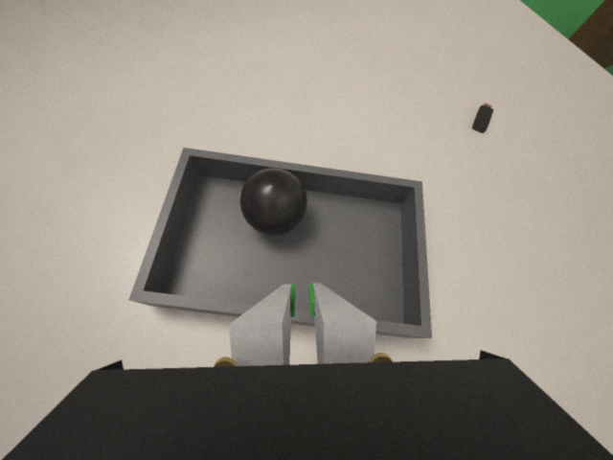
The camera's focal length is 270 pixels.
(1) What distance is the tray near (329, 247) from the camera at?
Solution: Roughly 20.3 centimeters
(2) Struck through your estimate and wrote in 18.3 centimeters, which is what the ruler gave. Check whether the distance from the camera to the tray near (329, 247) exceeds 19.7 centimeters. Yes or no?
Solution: No
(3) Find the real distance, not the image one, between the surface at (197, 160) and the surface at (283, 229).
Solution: Roughly 7.7 centimeters
